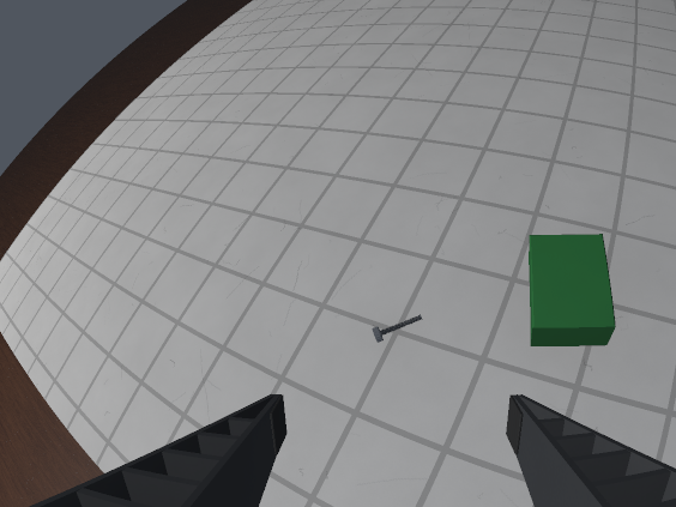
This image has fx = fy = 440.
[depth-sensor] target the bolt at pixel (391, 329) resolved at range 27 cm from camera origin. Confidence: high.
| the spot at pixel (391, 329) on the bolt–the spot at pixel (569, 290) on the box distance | 11.2 cm |
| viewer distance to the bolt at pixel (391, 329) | 27 cm |
